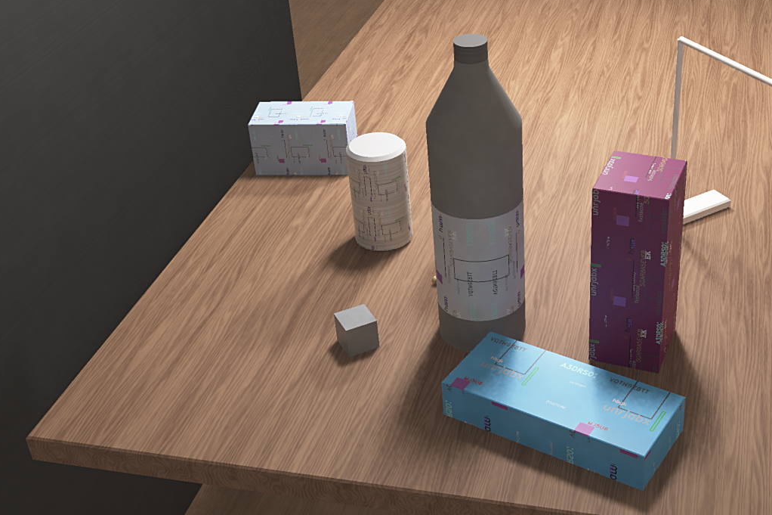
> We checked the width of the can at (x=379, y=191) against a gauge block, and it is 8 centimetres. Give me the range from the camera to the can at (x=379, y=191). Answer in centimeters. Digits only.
152.4
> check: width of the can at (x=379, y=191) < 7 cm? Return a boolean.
false
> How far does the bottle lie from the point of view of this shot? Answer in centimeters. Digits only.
126.2
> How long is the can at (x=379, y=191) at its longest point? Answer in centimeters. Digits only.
16.7
